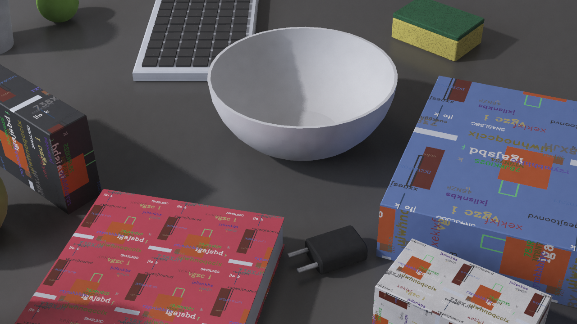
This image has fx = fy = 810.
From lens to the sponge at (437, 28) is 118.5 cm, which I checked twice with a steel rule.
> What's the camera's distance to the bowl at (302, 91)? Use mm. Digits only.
1104
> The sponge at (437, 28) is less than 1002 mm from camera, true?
no
